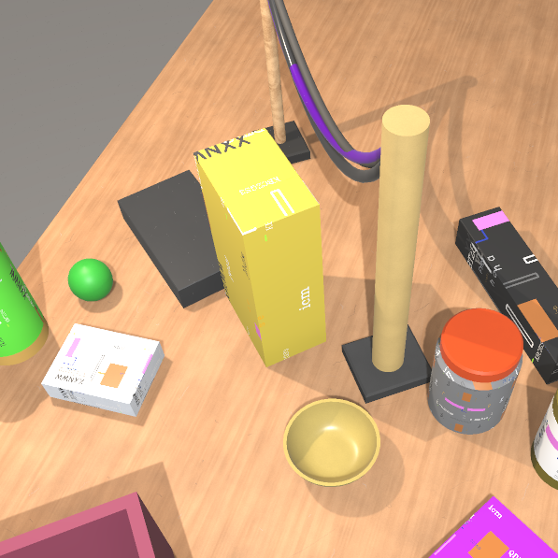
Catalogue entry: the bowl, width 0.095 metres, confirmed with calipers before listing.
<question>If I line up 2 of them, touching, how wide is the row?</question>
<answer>That would be 0.19 metres.</answer>
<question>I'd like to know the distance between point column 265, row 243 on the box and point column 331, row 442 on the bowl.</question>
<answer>The segment joining point column 265, row 243 on the box and point column 331, row 442 on the bowl has a length of 0.22 metres.</answer>
